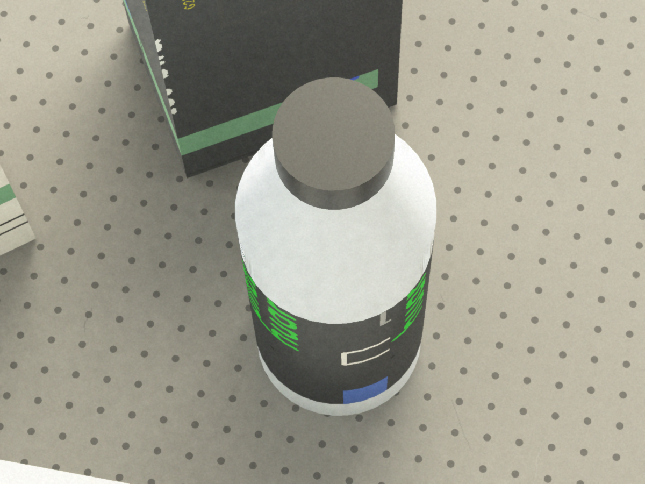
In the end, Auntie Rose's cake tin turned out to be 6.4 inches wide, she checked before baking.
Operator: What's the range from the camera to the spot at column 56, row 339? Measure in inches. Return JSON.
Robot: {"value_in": 23.6}
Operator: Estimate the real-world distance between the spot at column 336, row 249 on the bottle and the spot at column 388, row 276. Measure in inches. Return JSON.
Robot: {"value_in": 0.8}
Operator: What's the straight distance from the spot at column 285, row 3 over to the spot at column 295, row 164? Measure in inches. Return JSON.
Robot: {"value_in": 4.1}
